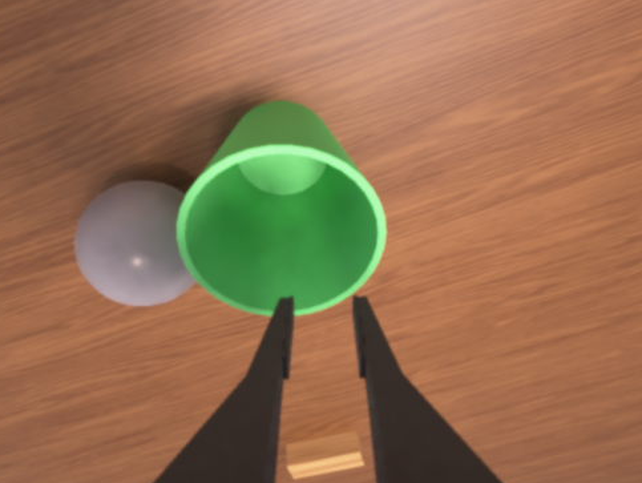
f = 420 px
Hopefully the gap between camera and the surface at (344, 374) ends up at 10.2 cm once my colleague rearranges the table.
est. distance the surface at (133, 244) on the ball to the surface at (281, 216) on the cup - 7.8 cm.
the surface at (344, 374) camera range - 36.1 cm.
